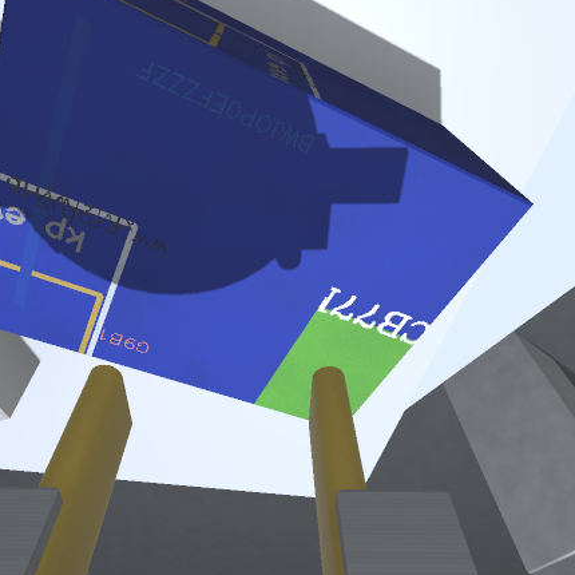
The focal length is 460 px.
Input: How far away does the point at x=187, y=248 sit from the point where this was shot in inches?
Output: approximately 5.2 inches
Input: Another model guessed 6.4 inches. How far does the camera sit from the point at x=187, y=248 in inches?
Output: approximately 5.2 inches
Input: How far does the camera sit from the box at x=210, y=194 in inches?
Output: approximately 4.8 inches
